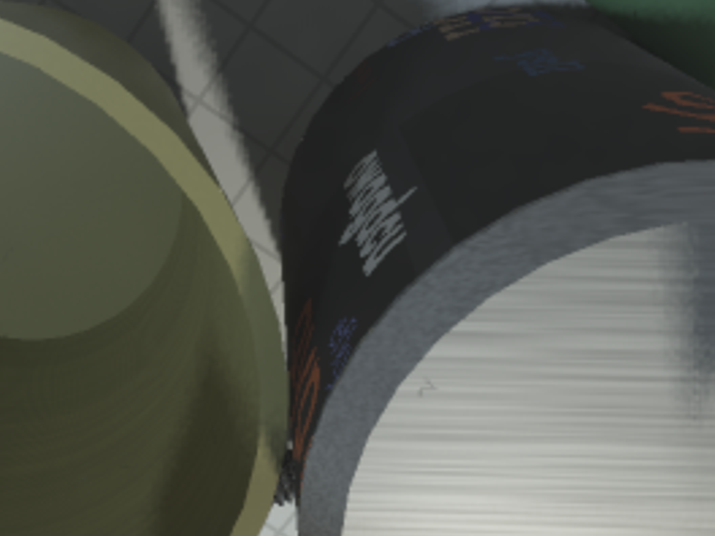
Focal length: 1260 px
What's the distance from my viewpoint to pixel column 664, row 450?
It's about 4.7 in away.
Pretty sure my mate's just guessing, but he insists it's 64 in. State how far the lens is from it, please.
Its depth is about 4.7 in.
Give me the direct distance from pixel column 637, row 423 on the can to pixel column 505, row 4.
4.4 in
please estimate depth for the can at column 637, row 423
It's about 4.7 in away.
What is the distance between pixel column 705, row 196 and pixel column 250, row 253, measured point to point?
Just about 1.7 in.
